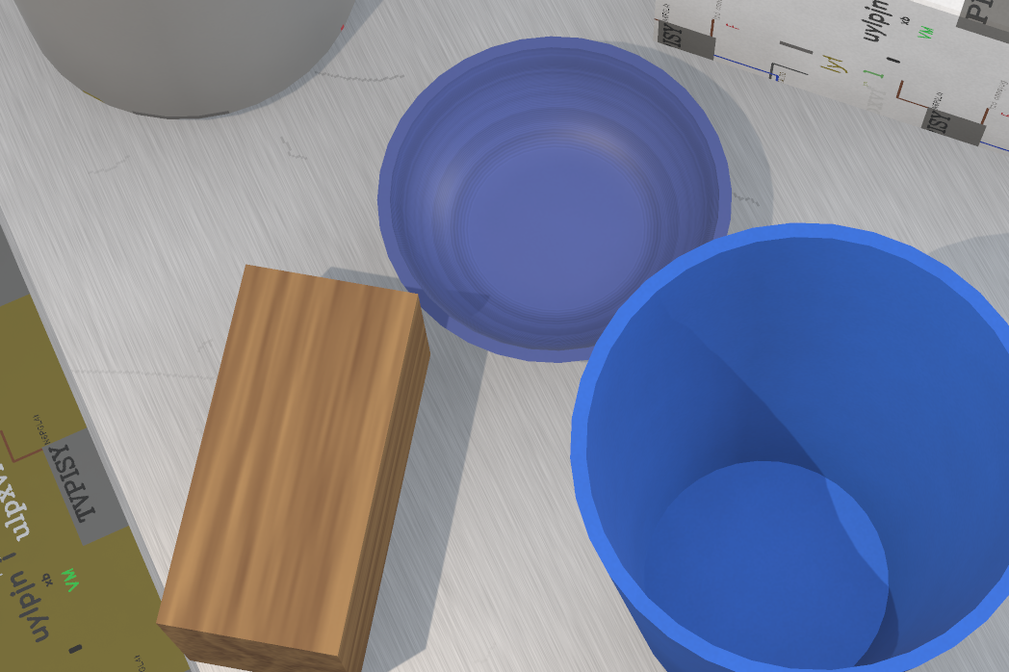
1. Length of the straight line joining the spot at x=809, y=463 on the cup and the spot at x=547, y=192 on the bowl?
9.5 centimetres
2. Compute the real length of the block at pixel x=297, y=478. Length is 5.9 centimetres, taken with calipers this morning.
5.9 centimetres
